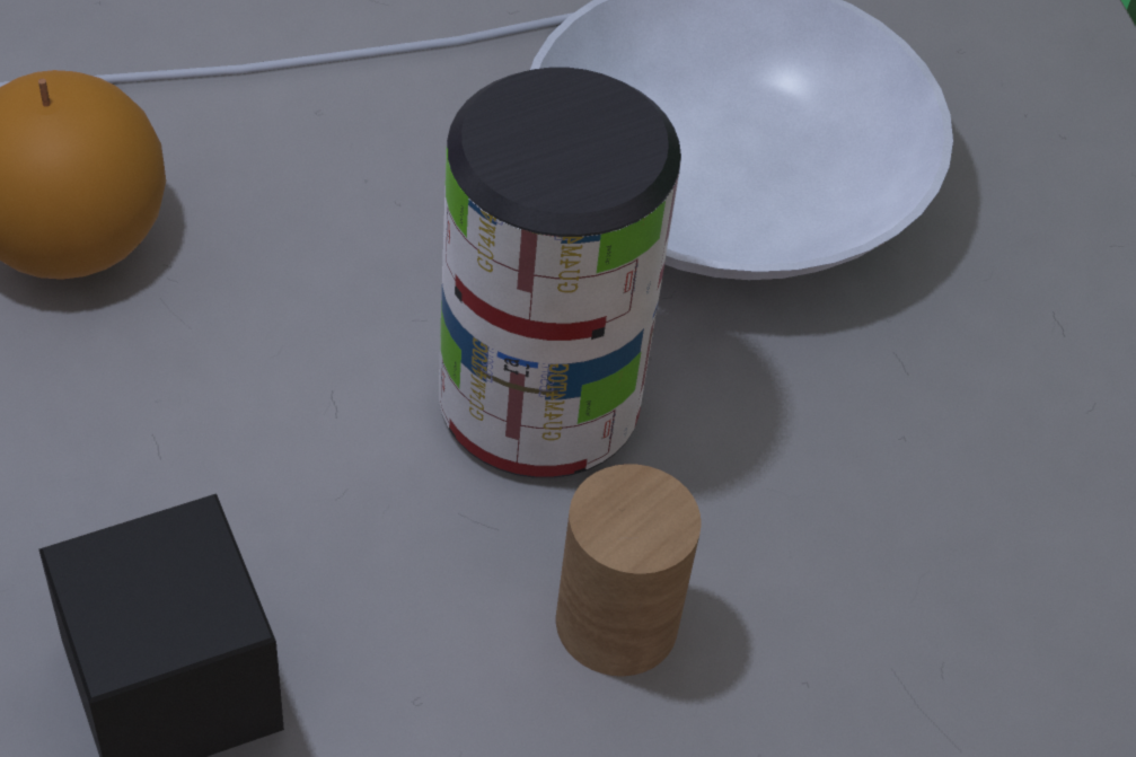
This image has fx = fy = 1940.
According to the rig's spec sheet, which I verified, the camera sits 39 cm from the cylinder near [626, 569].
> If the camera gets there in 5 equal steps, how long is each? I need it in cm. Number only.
7.8
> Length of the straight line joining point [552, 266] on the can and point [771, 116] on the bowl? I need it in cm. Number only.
15.7
